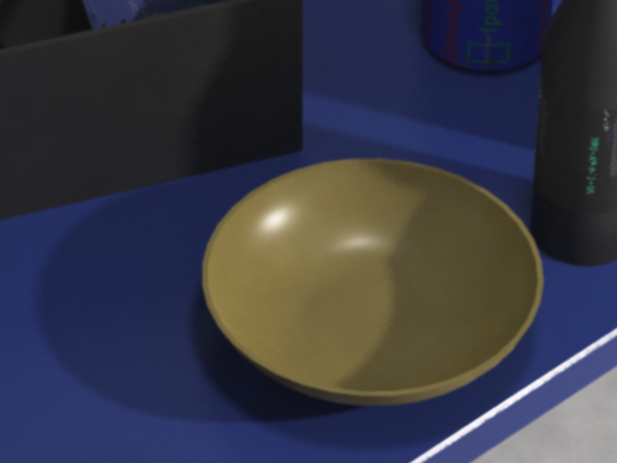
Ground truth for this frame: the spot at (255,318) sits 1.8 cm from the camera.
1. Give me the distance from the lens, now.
I think there's been a mix-up: it looks like 1.77 meters, not 1.8 cm.
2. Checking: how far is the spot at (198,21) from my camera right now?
1.79 meters
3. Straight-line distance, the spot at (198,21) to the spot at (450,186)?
0.17 meters
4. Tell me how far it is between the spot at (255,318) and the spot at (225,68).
0.15 meters
